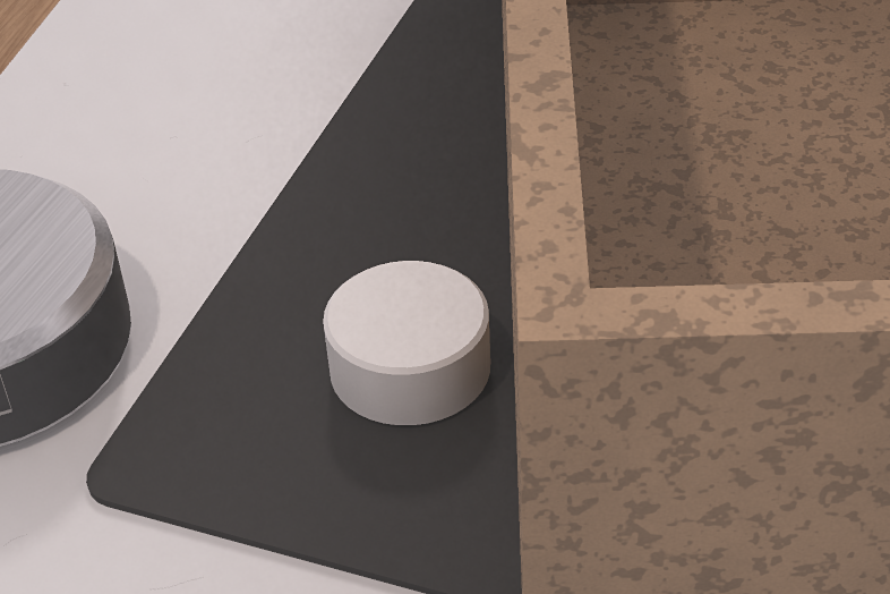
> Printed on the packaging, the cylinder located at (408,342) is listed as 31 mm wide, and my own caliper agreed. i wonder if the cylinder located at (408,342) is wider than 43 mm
nope
